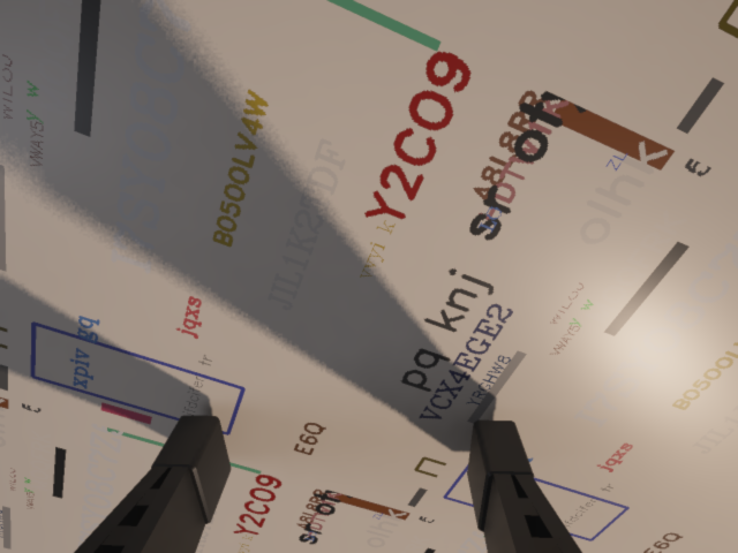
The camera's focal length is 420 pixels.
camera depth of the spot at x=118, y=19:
2.6 in
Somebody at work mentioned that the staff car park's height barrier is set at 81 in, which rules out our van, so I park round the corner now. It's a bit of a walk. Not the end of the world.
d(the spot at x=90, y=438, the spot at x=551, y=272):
4.8 in
